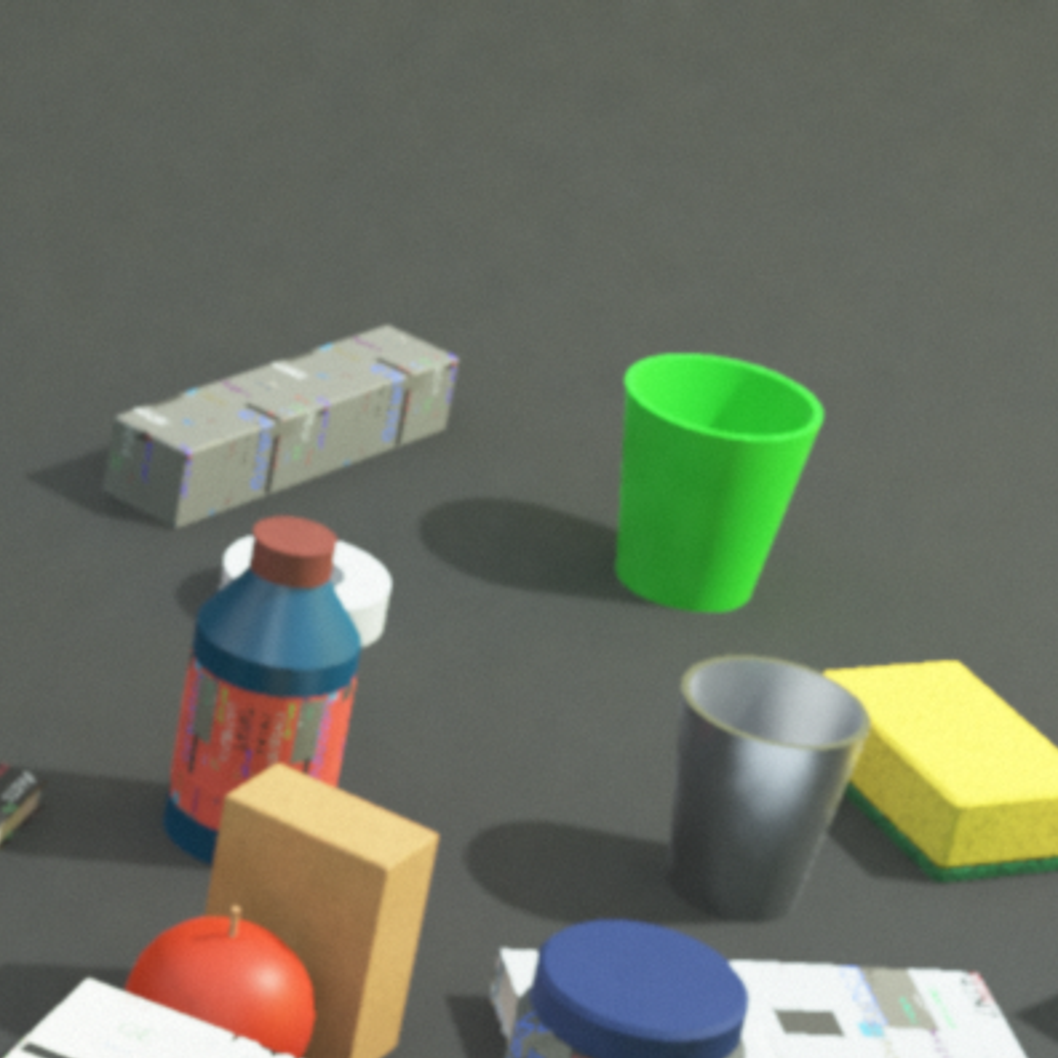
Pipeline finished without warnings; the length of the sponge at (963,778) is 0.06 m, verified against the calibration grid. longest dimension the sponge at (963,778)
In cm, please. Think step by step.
Actual size ~ 6.0 cm (given)
Answer: 6.0 cm
